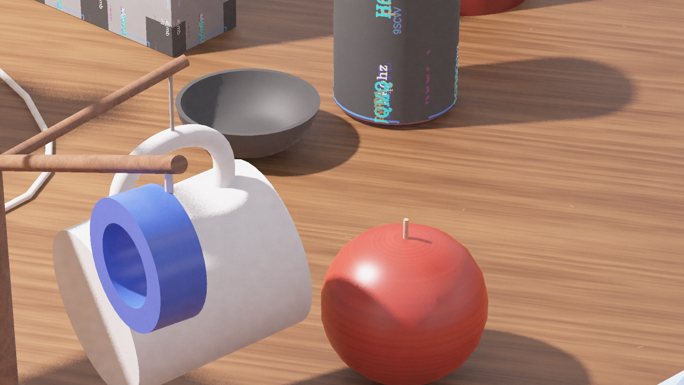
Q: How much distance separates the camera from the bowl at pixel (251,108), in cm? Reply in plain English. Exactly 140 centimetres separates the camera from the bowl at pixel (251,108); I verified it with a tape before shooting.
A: Depth: 140 centimetres.
